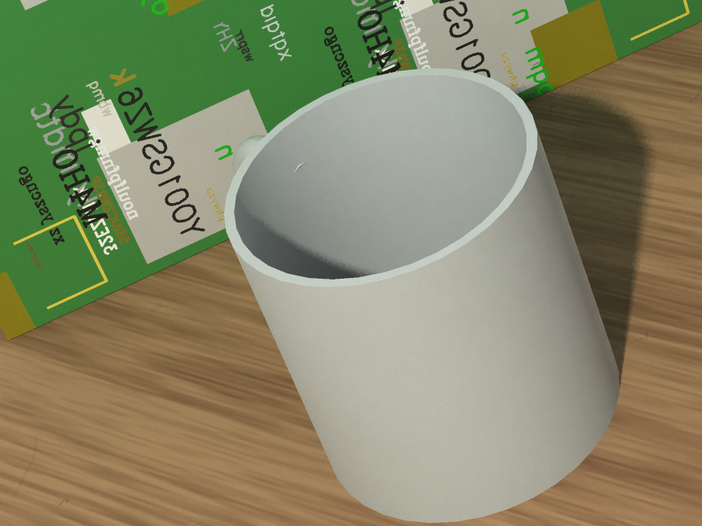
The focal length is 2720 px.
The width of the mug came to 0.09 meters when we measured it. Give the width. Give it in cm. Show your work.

Actual size ≈ 9.0 cm, as given
Answer: 9.0 cm
